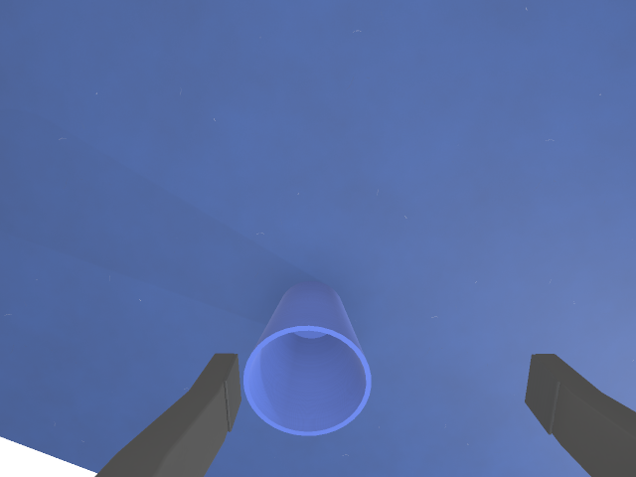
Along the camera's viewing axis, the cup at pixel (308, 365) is 27.6 centimeters out.
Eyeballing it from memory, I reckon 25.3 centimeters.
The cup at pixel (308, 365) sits 27.6 centimeters from the camera.
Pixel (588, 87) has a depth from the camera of 25.6 centimeters.
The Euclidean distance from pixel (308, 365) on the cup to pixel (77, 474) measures 130.5 centimeters.
